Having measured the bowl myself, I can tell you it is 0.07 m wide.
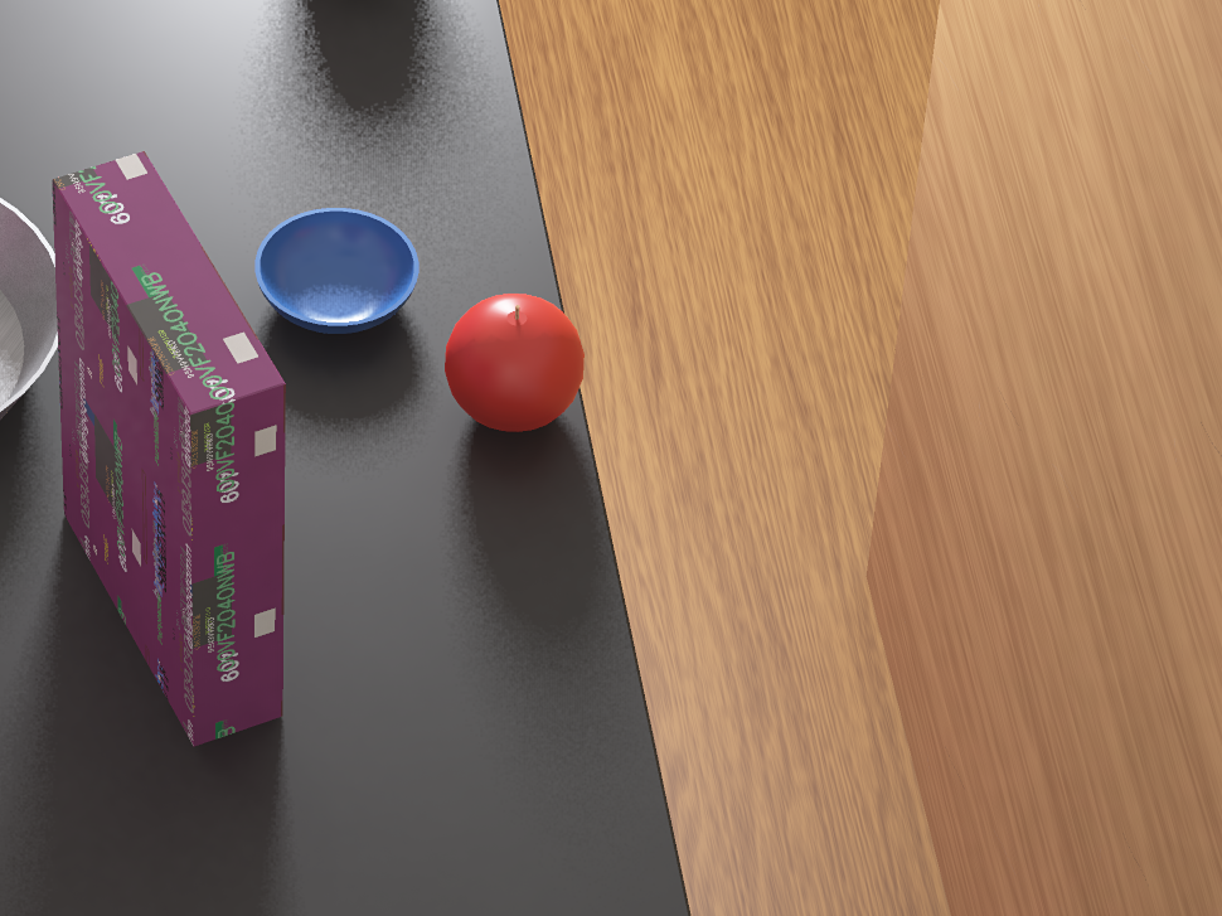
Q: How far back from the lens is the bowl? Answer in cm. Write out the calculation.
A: True size = 7.0 cm (as stated)
Opposite edges: (256, 270), (417, 270)
Apparent size = 417 - 256 = 161 px
Focal length: about 5510 px
Distance from the camera = focal length * true size / apparent size = 5510 * 7.0 / 161 = 239.6 cm
